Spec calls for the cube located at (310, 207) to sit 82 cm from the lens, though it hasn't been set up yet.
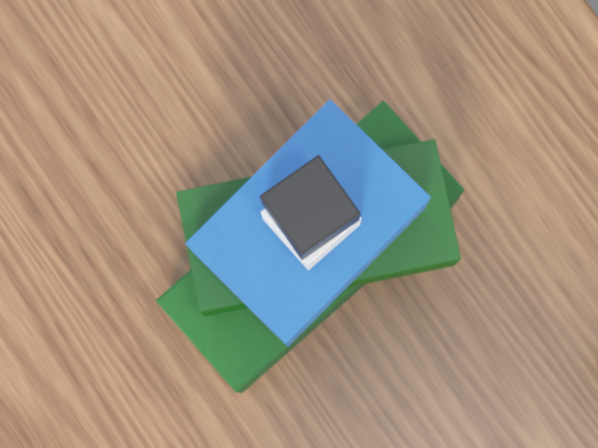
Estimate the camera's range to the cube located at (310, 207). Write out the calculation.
True size ≈ 3.0 cm
Opposite edges: (280, 228), (341, 185)
Size in pixels = √((341 - 280)² + (228 - 185)²) = 75 px
Focal length ≈ 1710 px
Distance = focal length · true size / size in pixels = 1710 · 3.0 / 75 = 68.4 cm
